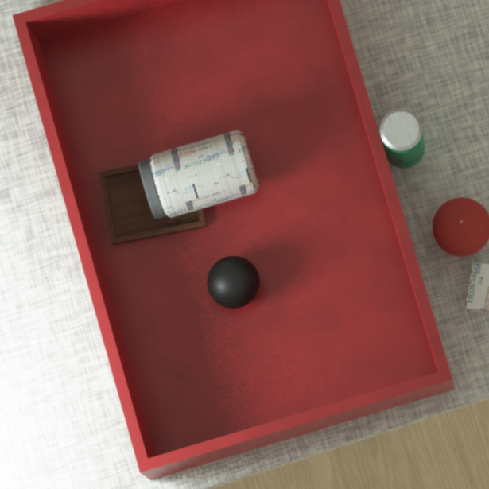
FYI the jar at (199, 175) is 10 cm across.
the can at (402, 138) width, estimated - 6 cm
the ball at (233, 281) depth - 490 cm
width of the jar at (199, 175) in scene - 10 cm
